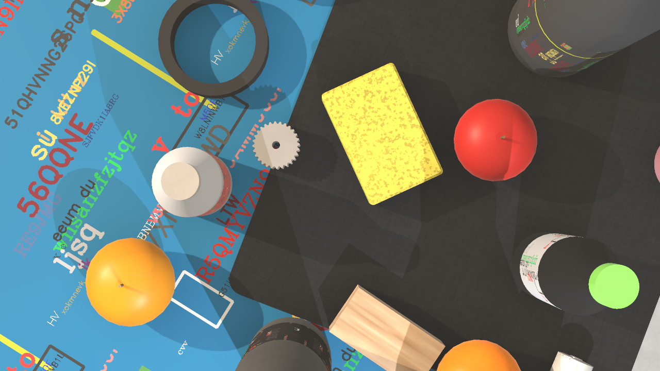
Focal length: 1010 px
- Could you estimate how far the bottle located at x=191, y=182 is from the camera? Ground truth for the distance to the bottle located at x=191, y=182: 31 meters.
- 31 meters can't be right. It looks like about 0.793 meters.
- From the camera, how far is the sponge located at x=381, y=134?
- Around 0.882 meters
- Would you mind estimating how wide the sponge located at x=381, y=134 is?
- Around 0.07 meters
